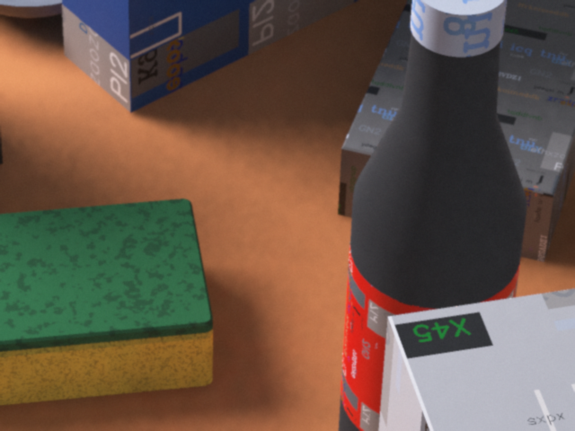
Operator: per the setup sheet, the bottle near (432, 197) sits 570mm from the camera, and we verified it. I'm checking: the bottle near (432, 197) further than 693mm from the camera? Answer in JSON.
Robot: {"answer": false}
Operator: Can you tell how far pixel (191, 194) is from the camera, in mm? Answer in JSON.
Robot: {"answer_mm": 738}
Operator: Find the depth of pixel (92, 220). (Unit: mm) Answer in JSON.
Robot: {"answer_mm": 690}
